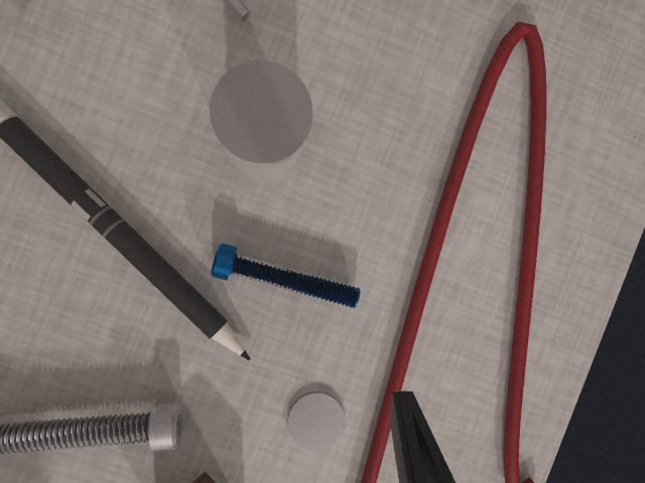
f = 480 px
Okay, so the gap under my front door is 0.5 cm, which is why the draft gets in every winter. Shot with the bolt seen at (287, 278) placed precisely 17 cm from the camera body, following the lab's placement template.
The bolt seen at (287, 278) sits 17 cm from the camera.
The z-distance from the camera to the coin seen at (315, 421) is 18 cm.
